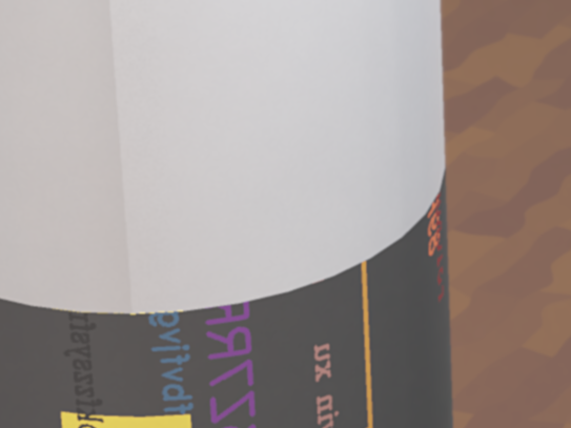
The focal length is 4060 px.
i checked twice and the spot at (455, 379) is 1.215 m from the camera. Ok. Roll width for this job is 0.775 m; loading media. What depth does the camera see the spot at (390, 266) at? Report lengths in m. It's 0.843 m away.
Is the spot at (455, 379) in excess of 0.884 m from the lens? yep
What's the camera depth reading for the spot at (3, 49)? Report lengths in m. The camera is 0.798 m from the spot at (3, 49).
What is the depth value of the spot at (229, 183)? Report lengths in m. 0.809 m.
